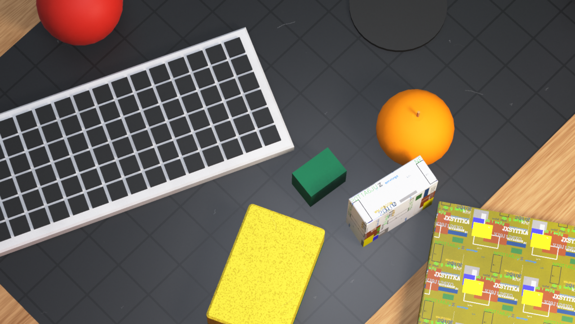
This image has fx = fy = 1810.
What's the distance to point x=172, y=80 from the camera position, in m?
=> 1.72 m
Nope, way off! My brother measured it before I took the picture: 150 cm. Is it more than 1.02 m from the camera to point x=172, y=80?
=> Yes
